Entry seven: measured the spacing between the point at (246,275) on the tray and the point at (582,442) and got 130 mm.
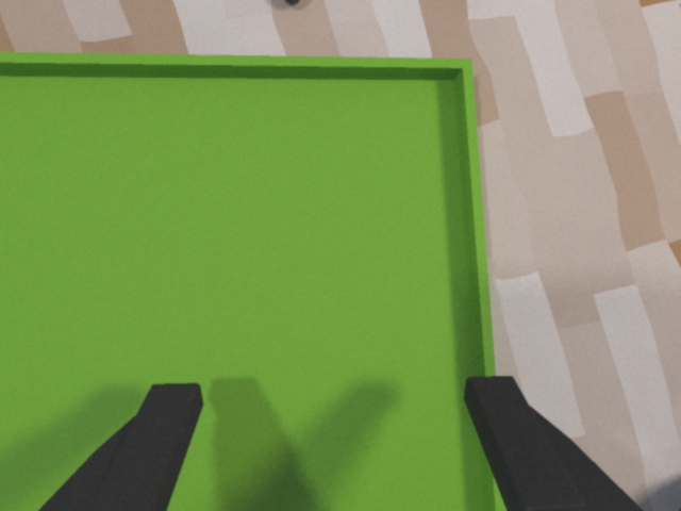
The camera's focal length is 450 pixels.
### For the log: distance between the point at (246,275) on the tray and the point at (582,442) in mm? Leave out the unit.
130

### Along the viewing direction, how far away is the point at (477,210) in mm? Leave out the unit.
150

